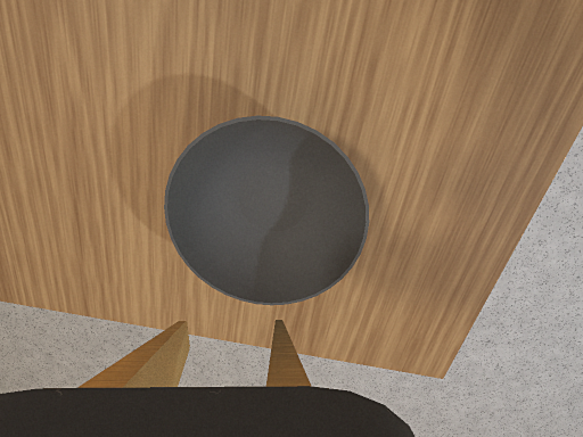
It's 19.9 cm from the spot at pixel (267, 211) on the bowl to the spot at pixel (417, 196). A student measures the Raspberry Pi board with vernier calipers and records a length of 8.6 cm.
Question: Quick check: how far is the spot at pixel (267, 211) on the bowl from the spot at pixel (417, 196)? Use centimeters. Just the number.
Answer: 19.9

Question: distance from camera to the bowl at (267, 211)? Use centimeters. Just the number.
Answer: 40.3

